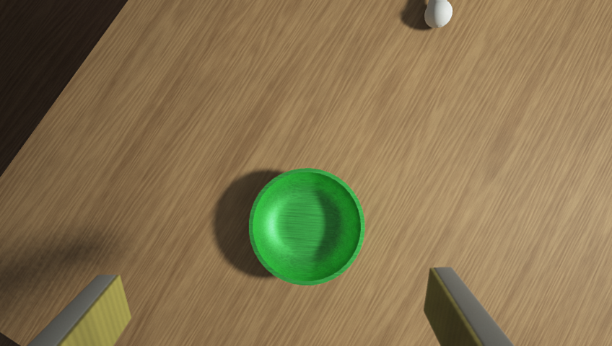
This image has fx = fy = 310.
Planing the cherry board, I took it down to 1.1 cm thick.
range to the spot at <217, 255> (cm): 24.8
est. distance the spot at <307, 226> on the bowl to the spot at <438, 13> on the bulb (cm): 20.2
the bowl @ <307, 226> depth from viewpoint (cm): 24.7
